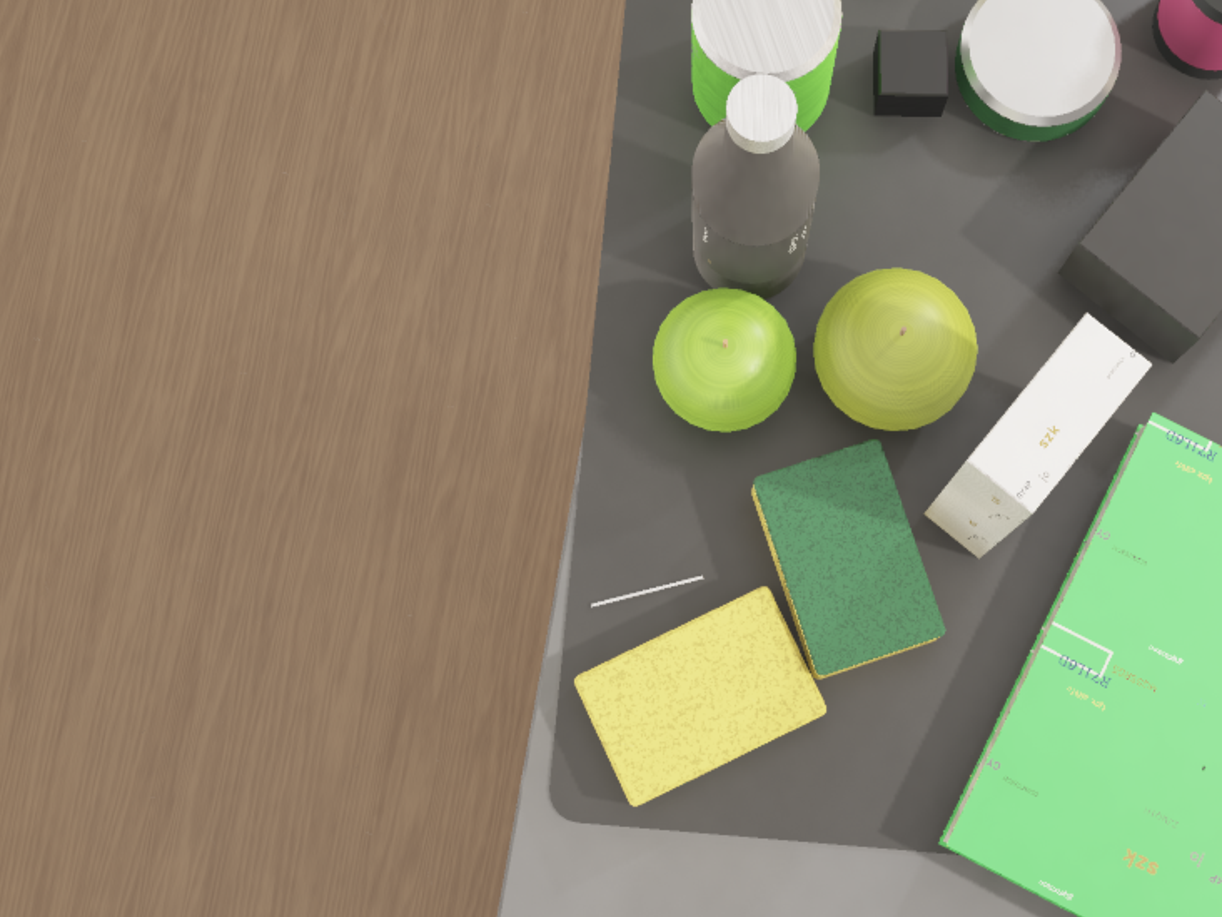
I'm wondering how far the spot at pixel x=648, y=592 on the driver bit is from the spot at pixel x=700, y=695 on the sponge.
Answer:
The segment joining the spot at pixel x=700, y=695 on the sponge and the spot at pixel x=648, y=592 on the driver bit has a length of 65 millimeters.
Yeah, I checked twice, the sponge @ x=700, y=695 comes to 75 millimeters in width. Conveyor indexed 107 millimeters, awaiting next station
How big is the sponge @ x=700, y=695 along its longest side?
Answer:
The span of the sponge @ x=700, y=695 along its longest direction is 115 millimeters.
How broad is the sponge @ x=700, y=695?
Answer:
The span of the sponge @ x=700, y=695 from edge to edge is 75 millimeters.
